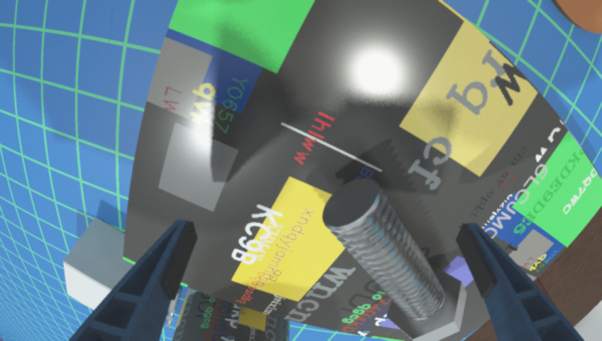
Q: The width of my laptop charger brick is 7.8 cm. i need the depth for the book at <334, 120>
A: The book at <334, 120> sits 8.6 cm from the camera.
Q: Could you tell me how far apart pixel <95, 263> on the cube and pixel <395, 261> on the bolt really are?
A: The straight-line distance between pixel <95, 263> on the cube and pixel <395, 261> on the bolt is 14.6 cm.
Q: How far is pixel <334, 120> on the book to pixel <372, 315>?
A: The segment joining pixel <334, 120> on the book and pixel <372, 315> has a length of 10.9 cm.
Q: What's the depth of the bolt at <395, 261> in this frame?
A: Measured from the camera, the bolt at <395, 261> is 8.3 cm away.
